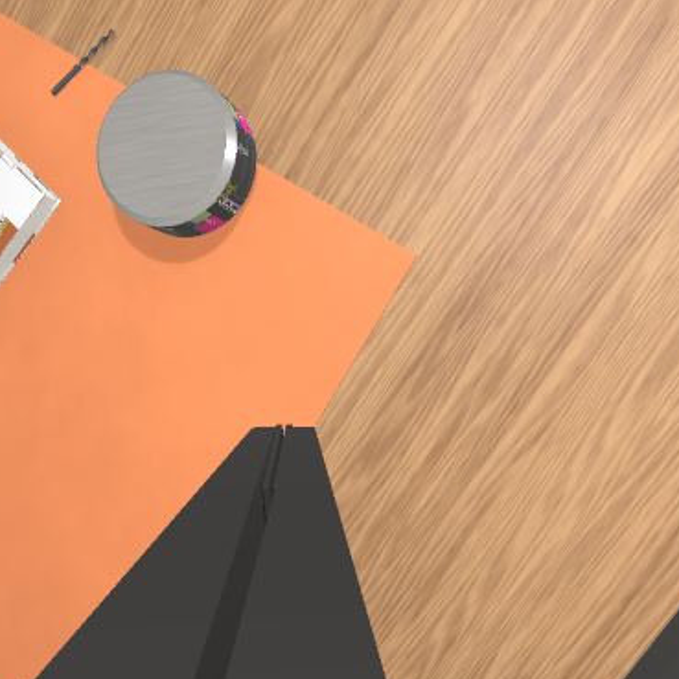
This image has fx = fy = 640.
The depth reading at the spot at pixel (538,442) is 331 millimeters.
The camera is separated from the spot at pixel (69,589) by 399 millimeters.
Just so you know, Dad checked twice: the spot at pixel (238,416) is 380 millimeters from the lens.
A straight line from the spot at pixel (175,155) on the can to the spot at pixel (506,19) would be 192 millimeters long.
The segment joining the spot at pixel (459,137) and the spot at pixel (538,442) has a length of 171 millimeters.
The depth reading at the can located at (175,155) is 362 millimeters.
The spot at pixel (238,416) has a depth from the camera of 380 millimeters.
